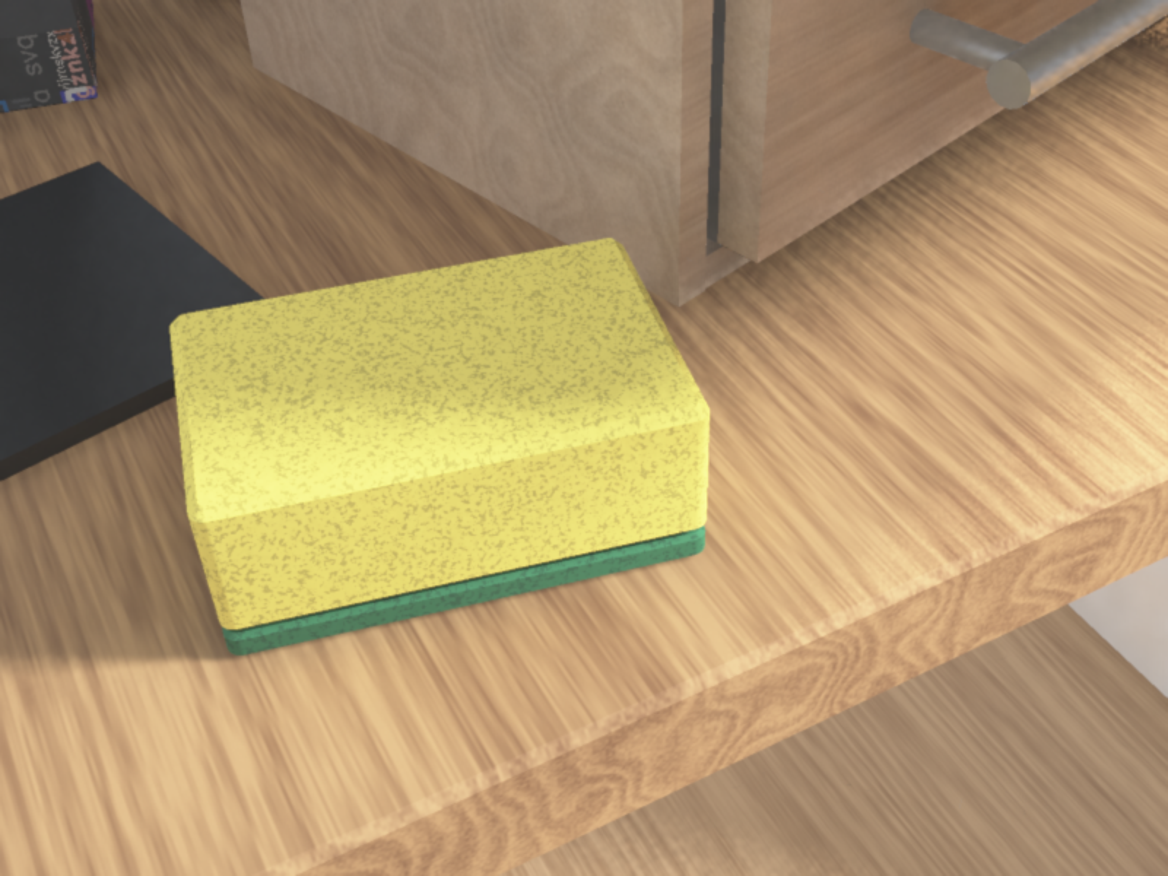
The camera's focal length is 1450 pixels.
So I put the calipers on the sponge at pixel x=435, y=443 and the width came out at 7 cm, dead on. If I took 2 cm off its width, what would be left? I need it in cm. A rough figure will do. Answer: Going by the figure you gave, it's 5 cm.
